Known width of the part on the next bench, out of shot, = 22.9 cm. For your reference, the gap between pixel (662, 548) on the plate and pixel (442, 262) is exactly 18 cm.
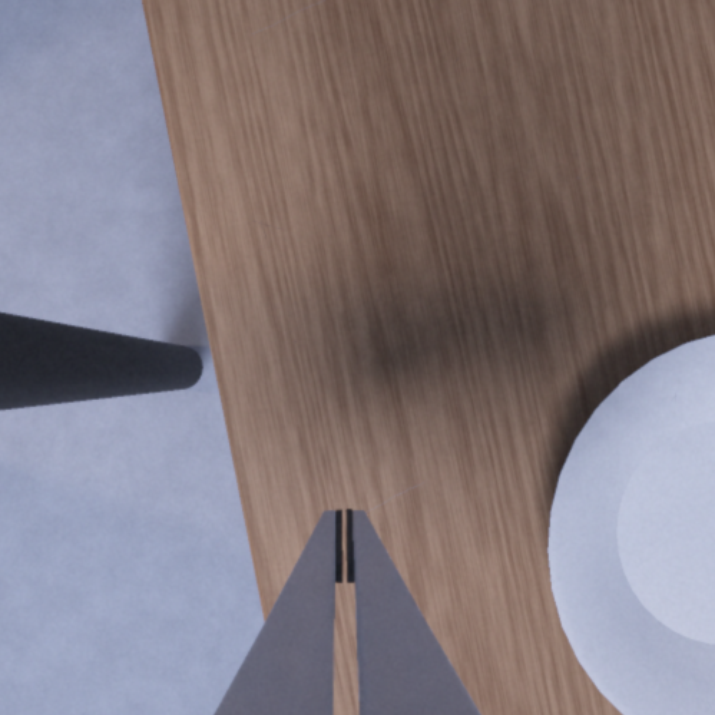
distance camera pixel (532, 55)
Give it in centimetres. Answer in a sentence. The distance from the camera to pixel (532, 55) is 26.5 centimeters.
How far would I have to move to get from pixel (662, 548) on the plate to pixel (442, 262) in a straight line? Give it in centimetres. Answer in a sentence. The Euclidean distance from pixel (662, 548) on the plate to pixel (442, 262) measures 18 centimeters.
